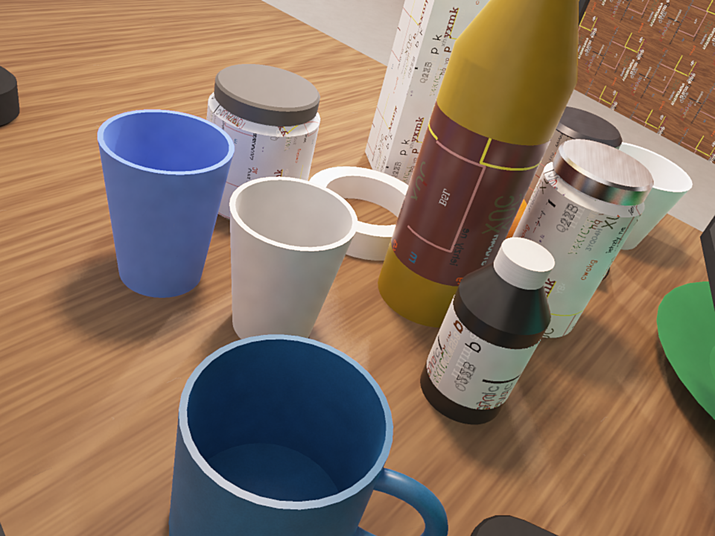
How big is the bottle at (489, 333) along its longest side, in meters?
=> close to 0.12m
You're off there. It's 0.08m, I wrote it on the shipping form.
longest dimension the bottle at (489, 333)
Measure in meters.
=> It's 0.08m.
